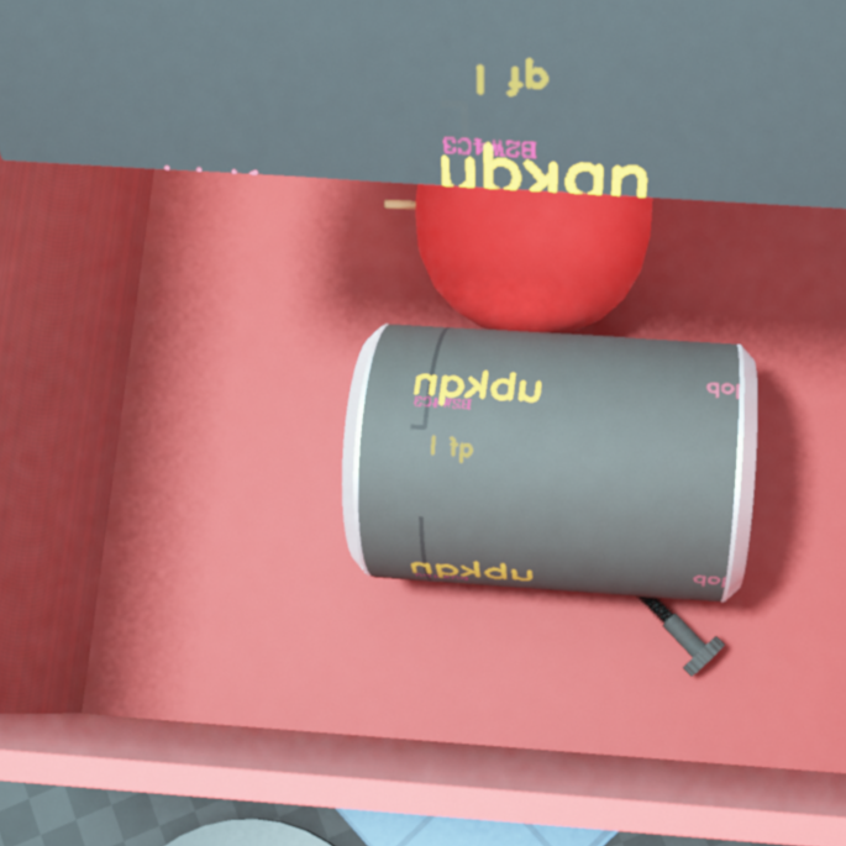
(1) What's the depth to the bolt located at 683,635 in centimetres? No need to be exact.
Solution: 41cm
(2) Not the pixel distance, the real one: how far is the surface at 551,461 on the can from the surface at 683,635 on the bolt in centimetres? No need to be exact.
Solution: 8cm
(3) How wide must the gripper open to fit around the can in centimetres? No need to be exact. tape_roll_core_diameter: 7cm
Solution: 7cm
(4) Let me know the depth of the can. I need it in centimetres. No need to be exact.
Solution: 36cm
